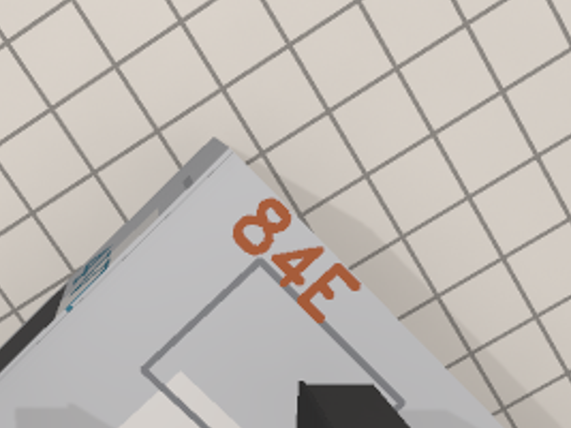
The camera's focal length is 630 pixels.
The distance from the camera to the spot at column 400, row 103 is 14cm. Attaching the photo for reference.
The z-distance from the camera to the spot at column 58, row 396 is 11cm.
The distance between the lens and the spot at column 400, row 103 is 14cm.
